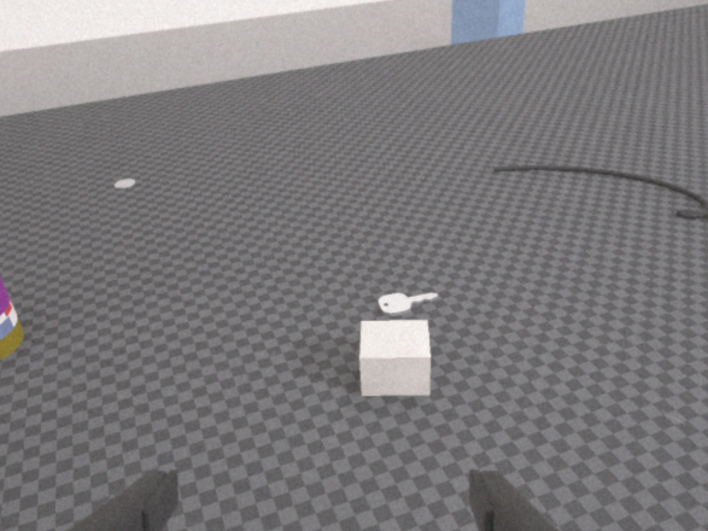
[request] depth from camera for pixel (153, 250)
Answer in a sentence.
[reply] The camera is 56.1 cm from pixel (153, 250).
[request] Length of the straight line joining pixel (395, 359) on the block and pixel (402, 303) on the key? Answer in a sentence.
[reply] My estimate is 9.5 cm.
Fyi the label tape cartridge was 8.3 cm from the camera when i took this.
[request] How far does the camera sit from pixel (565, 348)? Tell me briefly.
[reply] 42.8 cm, roughly.
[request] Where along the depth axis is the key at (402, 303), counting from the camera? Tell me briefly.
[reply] About 47.3 cm.
